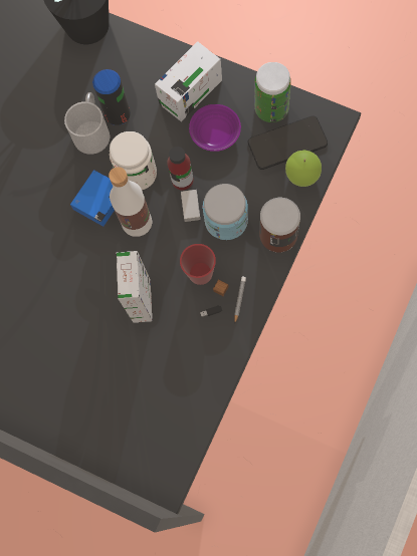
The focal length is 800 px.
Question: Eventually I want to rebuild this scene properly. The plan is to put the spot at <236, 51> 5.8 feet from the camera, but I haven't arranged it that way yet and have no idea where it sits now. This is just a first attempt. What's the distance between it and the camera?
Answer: 8 feet

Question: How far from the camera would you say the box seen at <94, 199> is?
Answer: 5.1 feet

